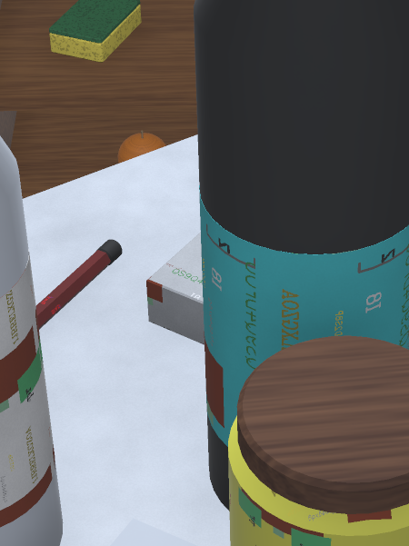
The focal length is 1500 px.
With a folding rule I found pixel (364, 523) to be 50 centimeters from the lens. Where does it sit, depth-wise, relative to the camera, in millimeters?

500

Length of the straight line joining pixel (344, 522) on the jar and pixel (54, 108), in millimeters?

1275

